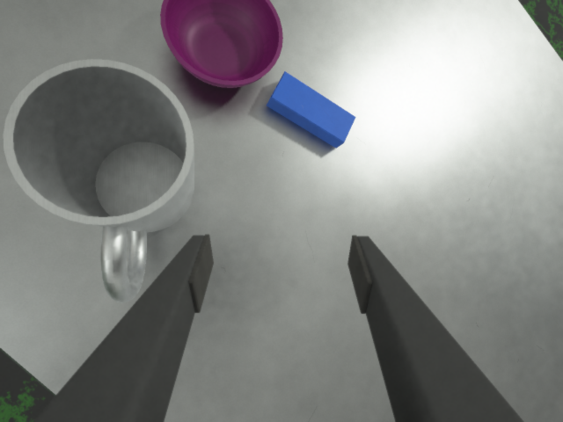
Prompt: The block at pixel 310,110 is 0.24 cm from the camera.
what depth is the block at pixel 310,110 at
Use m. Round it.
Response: 0.24 cm can't be right. It looks like about 0.24 m.

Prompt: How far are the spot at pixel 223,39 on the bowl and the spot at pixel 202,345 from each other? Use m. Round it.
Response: 0.23 m.

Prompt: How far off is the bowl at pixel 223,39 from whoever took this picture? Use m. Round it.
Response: 0.24 m.

